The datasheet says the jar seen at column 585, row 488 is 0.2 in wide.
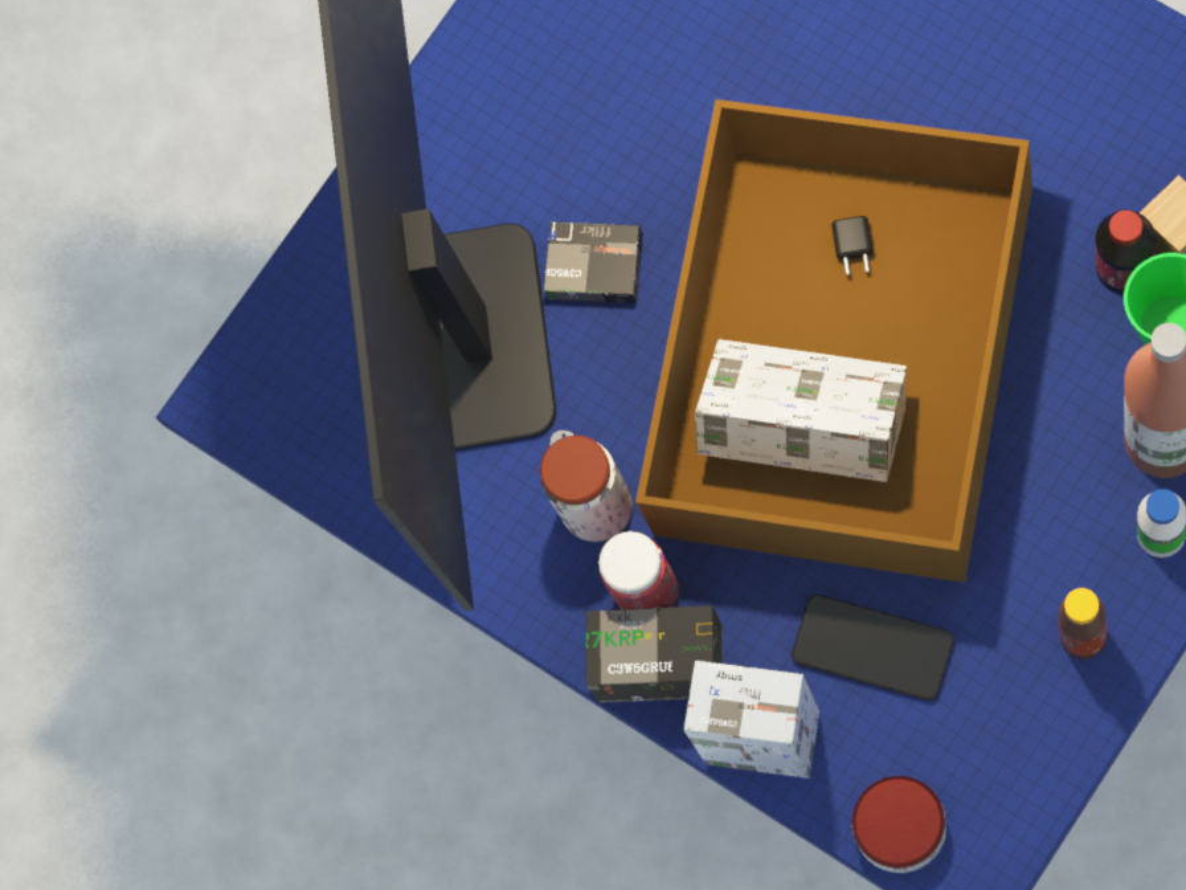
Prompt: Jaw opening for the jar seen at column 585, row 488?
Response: Roughly 0.2 ft. The 0.2 in figure must have the wrong number or unit.

